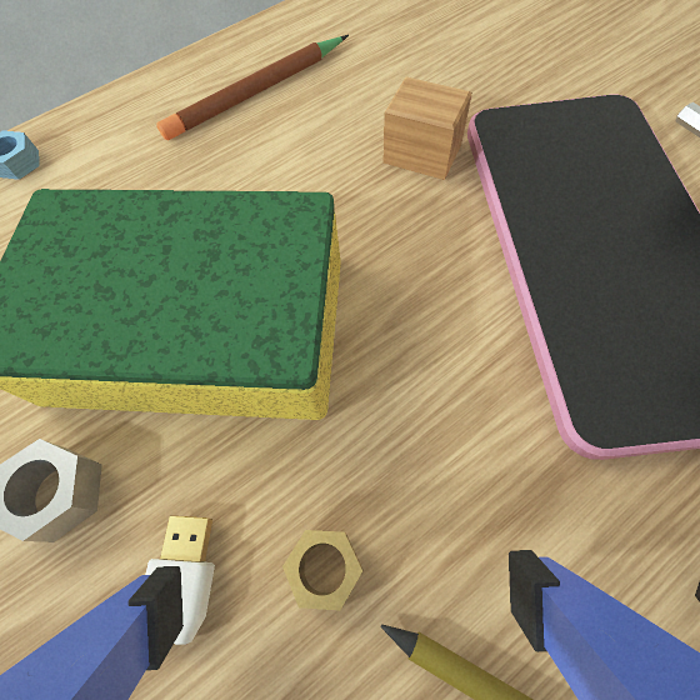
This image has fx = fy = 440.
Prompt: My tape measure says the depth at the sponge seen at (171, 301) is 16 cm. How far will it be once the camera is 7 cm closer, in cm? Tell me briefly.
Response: It works out to 9 cm.

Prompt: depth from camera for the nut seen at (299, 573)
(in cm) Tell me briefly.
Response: That's 15 cm.

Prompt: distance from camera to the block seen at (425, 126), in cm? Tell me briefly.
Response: It's 21 cm away.

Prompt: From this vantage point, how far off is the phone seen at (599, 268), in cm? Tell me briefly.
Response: That's 20 cm.

